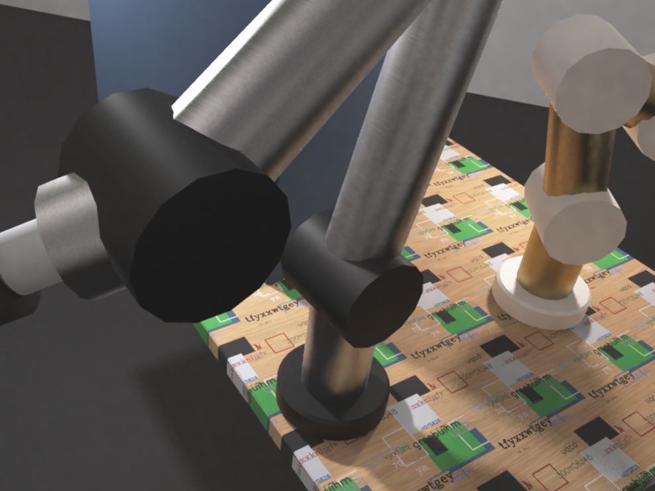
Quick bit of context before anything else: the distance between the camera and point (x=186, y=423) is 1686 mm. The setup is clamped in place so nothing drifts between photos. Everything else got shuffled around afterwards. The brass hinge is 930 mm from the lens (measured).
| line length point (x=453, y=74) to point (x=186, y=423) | 1302 mm |
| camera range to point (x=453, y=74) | 627 mm |
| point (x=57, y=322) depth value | 1914 mm |
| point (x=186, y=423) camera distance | 1686 mm |
